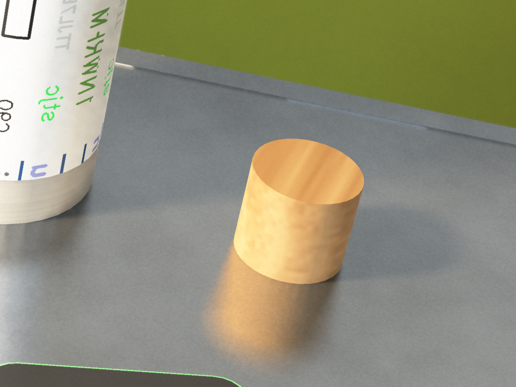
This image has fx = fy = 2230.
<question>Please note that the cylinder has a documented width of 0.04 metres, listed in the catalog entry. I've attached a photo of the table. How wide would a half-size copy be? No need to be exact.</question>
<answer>0.02 metres</answer>
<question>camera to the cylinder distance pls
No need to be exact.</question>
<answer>Approx. 0.78 metres</answer>
